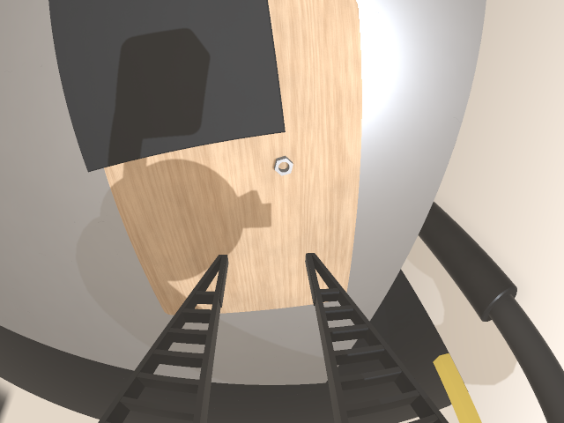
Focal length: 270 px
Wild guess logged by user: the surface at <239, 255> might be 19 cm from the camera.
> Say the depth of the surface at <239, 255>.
24.9 cm from the camera.
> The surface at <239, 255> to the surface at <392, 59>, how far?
Close to 21.6 cm.
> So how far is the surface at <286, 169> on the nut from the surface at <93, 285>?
roughly 25.9 cm
